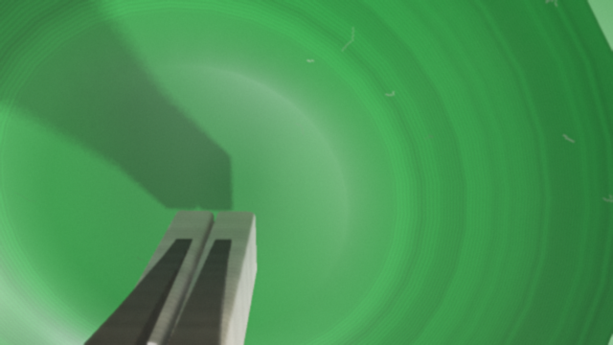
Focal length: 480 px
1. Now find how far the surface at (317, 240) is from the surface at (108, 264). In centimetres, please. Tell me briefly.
Close to 5.5 cm.
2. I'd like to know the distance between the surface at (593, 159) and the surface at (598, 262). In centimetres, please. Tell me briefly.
approx 2.1 cm
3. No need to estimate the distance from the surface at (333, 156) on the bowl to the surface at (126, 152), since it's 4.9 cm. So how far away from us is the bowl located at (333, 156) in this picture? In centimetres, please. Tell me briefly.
That's 11.4 cm.
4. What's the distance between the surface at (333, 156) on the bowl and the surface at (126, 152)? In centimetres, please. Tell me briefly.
You said it's 4.9 cm.
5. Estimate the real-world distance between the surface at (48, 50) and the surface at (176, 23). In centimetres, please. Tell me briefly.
It comes to 2.9 cm.
